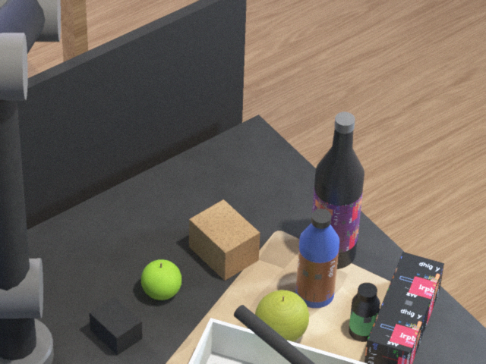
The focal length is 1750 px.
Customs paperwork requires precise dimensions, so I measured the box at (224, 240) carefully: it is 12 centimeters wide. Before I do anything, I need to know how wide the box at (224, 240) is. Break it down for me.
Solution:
Real size ≈ 12.0 cm (given)
There's nothing to calculate: the width is 12.0 cm.
